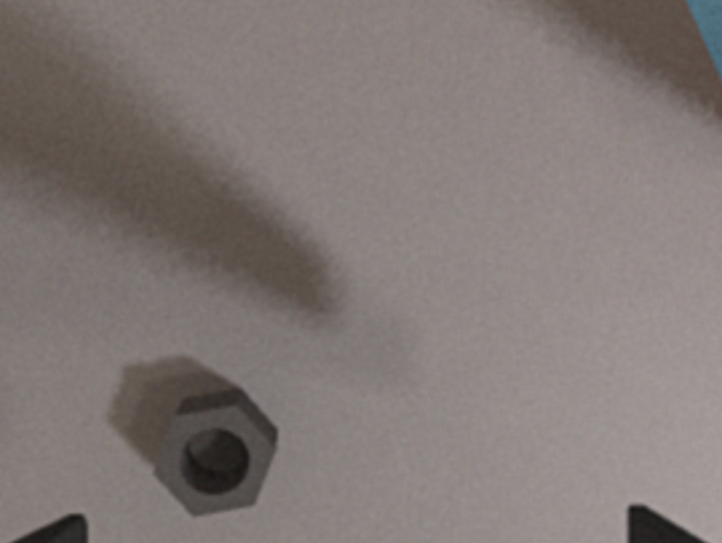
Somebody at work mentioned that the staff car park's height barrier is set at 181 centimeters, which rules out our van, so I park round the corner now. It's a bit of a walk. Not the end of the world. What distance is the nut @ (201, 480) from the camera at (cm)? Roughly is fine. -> ~15 centimeters
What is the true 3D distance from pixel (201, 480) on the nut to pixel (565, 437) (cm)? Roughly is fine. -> ~7 centimeters
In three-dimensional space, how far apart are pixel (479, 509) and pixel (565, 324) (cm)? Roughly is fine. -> ~4 centimeters
